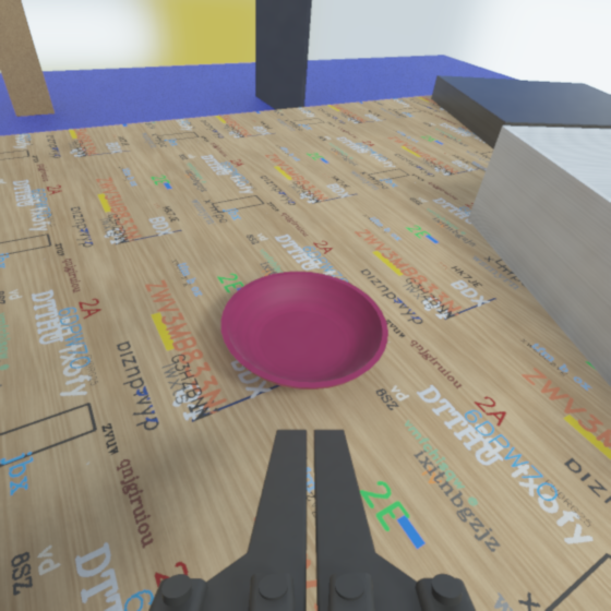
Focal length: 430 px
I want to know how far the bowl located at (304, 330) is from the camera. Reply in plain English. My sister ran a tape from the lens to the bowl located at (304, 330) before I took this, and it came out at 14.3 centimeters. The depth of the bowl located at (304, 330) is 14.3 centimeters.
